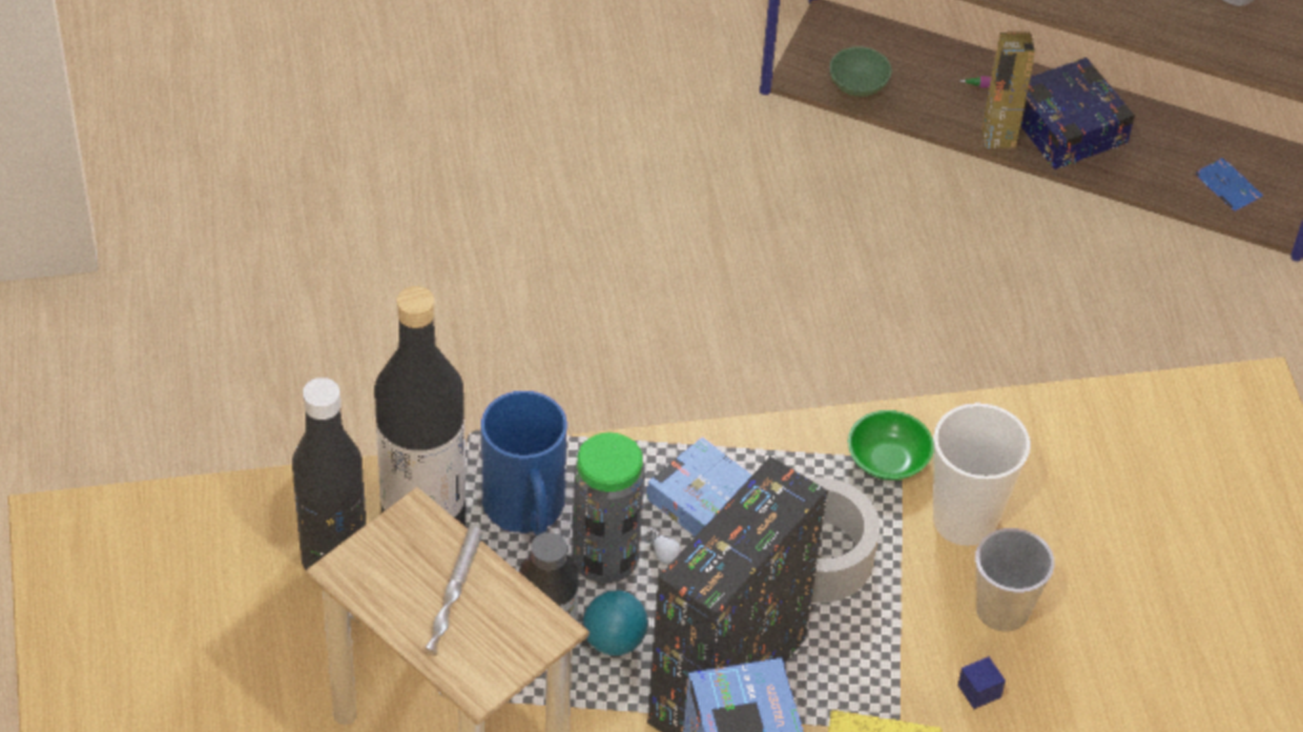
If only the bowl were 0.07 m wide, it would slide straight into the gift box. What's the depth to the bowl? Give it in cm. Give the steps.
Real size ≈ 7.8 cm
Edges: (847, 445), (933, 445)
Size in pixels = 933 − 847 = 86 px
Focal length ≈ 2930 px
Distance from the camera = focal length × real size / size in pixels = 2930 × 7.8 / 86 = 265.7 cm
